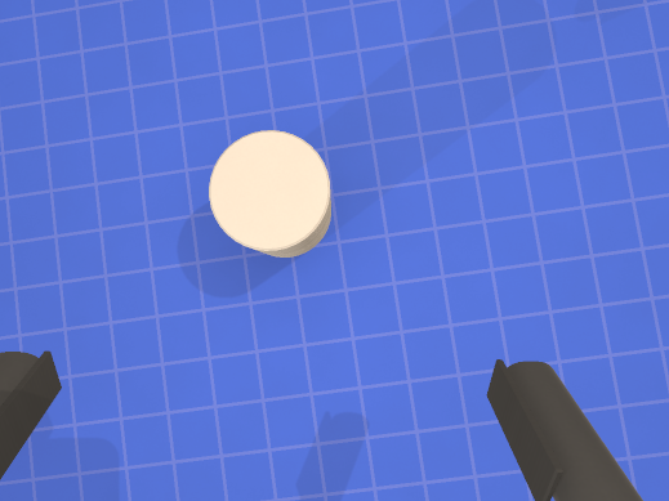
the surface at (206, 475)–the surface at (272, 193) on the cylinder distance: 123 millimeters
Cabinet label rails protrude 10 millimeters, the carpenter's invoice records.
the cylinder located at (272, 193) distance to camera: 144 millimeters
